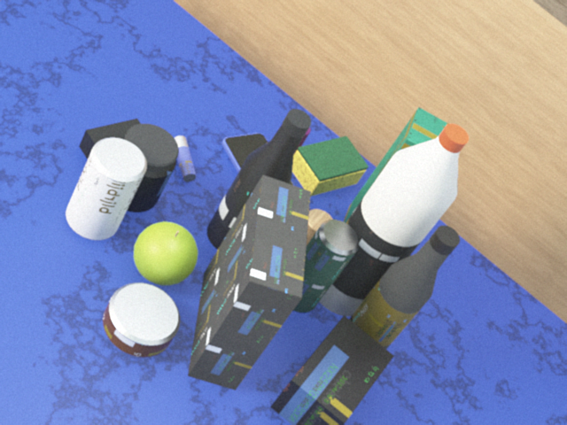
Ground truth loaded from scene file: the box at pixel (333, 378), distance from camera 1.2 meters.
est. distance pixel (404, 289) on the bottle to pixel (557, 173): 0.5 meters.
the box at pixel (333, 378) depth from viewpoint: 1.2 meters.
